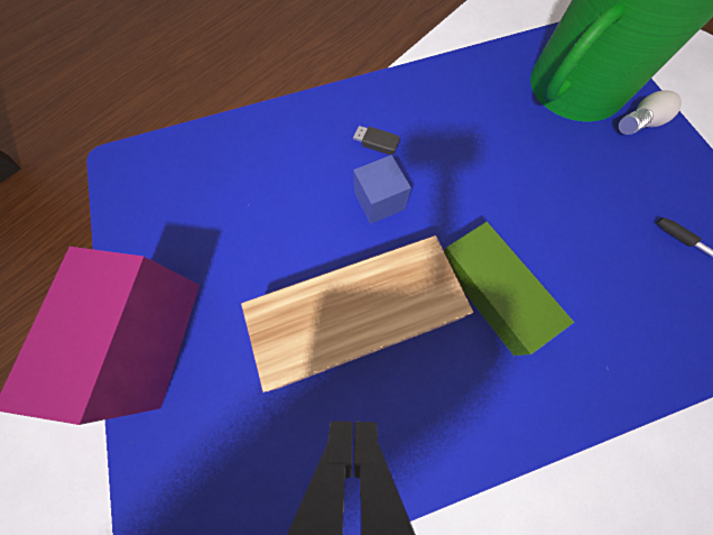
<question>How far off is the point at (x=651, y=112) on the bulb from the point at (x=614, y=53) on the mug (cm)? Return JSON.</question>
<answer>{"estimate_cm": 7.2}</answer>
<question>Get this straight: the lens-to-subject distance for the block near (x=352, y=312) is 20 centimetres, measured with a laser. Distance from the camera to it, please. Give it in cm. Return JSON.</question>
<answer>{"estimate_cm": 20}</answer>
